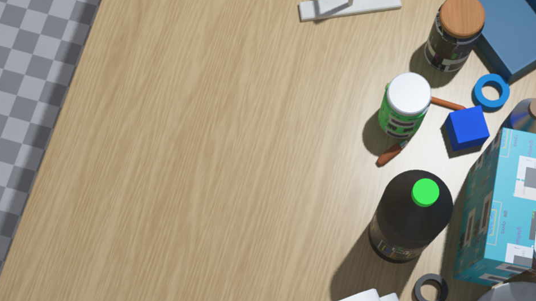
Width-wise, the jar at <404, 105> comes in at 0.06 metres.
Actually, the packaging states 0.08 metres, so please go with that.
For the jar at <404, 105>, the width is 0.08 metres.
